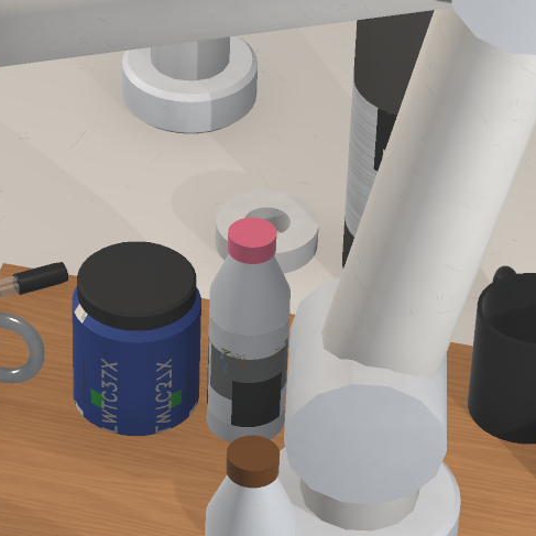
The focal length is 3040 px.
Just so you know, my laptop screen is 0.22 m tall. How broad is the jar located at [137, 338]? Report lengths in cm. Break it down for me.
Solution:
Distance from the camera ≈ 192.2 cm
Endpoints: (73, 338), (199, 338)
Apparent span = 199 − 73 = 126 px
True span = distance from the camera × apparent span / focal length = 192.2 × 126 / 3040 = 8.0 cm
